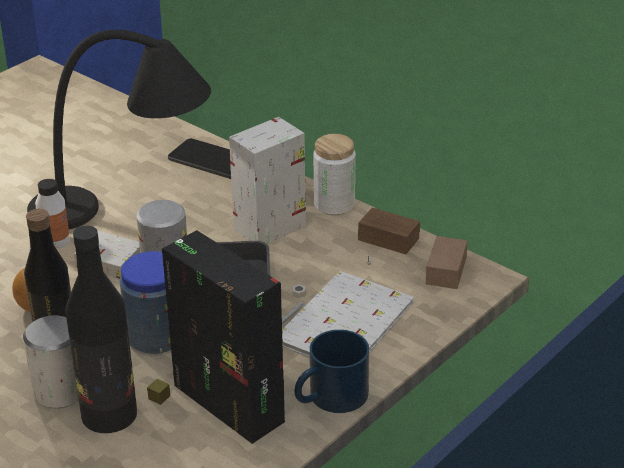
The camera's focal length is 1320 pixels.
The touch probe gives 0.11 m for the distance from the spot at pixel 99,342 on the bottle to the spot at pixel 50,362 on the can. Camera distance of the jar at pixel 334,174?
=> 2.04 m
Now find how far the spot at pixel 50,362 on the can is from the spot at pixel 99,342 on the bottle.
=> 0.11 m
